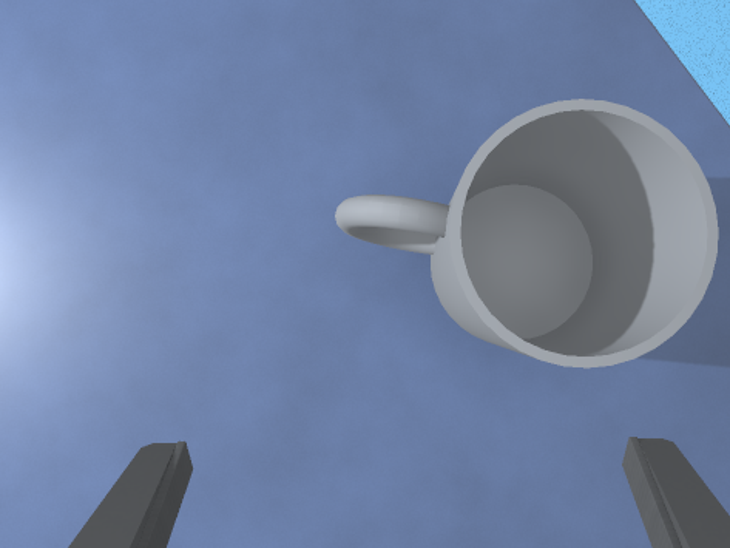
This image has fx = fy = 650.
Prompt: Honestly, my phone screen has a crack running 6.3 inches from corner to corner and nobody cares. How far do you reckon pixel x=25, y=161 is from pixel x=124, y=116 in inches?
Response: 1.9 inches

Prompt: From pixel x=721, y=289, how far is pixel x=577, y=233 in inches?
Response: 2.7 inches

